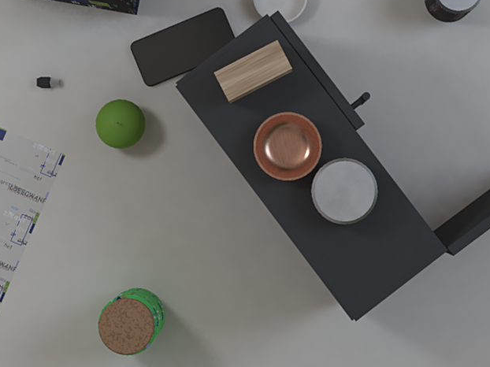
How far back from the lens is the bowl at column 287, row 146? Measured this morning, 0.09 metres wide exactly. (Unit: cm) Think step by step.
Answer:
Physical size ~ 9.0 cm (your figure)
Opposite edges: (254, 146), (321, 146)
Apparent size = 321 - 254 = 67 px
Focal length ~ 1210 px
Distance from the camera = focal length * physical size / apparent size = 1210 * 9.0 / 67 = 162.5 cm
